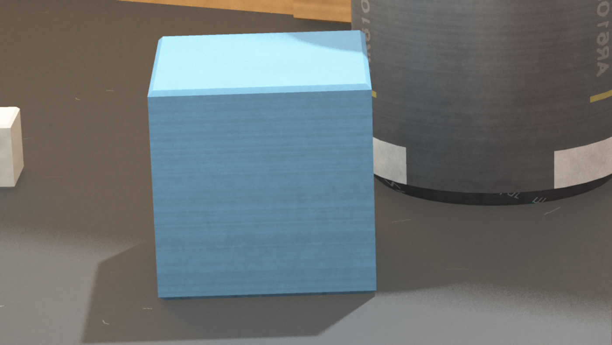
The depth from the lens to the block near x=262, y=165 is 647 mm.
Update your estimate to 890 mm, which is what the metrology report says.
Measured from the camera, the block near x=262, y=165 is 890 mm away.
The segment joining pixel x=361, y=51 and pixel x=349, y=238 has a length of 76 mm.
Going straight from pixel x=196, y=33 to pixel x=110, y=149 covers 208 mm.
